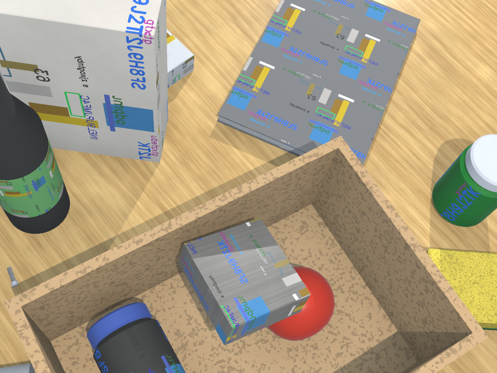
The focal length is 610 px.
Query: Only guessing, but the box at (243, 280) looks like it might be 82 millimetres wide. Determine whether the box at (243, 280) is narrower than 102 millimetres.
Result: yes
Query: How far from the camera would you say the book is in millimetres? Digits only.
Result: 692
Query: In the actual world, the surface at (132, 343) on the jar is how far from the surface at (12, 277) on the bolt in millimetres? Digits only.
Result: 149
